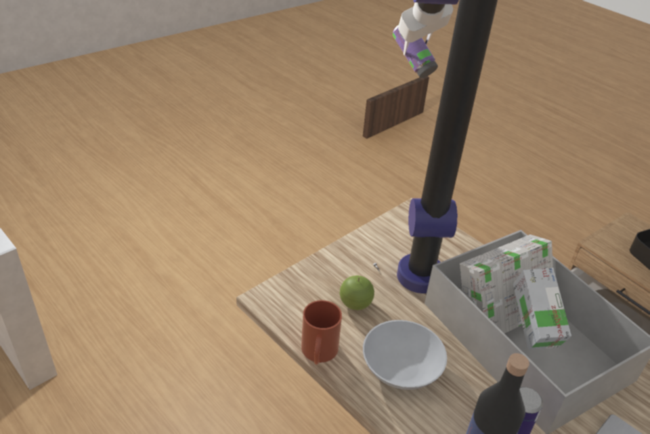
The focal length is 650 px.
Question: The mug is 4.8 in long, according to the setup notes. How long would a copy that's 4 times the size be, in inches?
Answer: 19.2 in

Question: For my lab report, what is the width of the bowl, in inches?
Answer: 6.5 in

